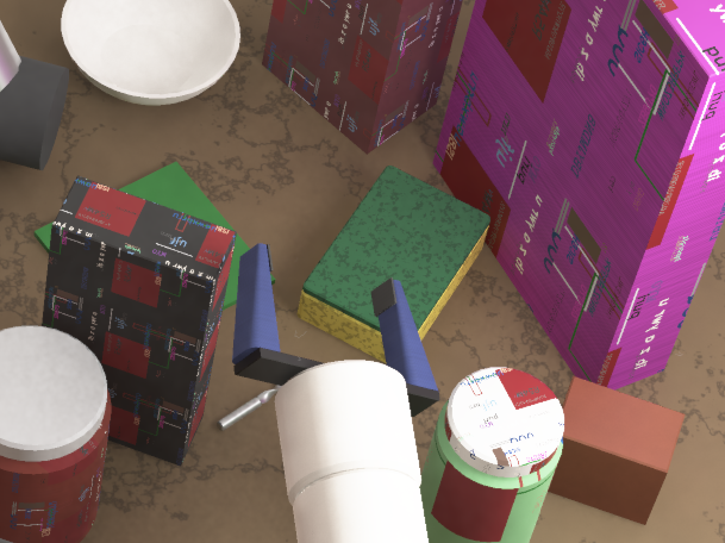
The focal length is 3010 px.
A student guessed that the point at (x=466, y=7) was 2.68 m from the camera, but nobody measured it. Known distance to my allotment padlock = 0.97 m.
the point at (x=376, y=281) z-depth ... 1.79 m.
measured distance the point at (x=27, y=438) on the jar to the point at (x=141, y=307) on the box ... 0.1 m.
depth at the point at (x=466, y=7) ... 1.98 m.
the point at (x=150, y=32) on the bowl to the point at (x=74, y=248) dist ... 0.34 m.
